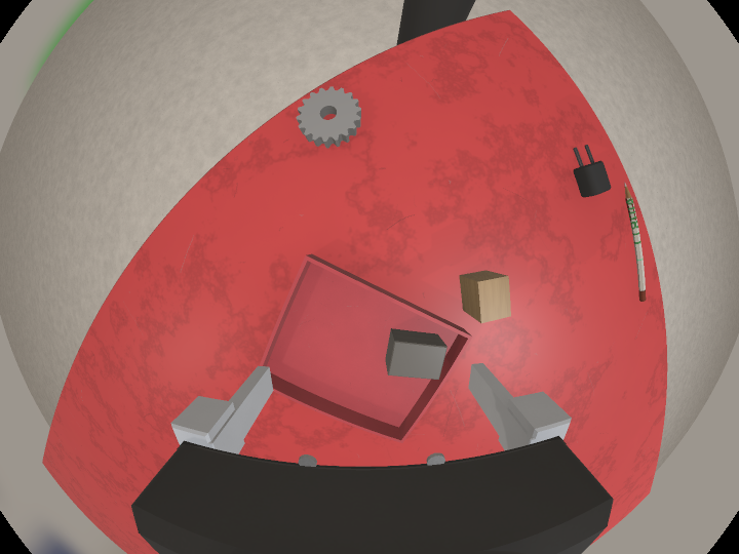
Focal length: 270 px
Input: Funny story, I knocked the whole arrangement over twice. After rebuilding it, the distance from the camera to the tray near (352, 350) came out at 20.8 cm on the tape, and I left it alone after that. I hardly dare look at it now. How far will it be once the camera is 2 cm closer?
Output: 18.8 cm
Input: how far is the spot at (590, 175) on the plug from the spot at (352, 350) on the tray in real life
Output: 25.7 cm
